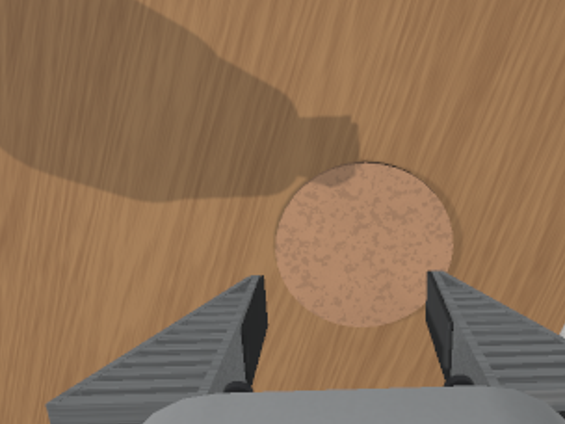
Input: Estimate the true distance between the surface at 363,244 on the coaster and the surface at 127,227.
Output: Approx. 11.9 centimeters.
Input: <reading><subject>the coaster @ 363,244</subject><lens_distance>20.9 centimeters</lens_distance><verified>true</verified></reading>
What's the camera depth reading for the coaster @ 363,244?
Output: 20.9 centimeters.
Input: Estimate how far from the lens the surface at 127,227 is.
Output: Approx. 22.4 centimeters.
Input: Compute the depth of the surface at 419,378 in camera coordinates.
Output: Approx. 23.8 centimeters.
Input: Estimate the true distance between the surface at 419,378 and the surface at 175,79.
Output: Approx. 20.5 centimeters.
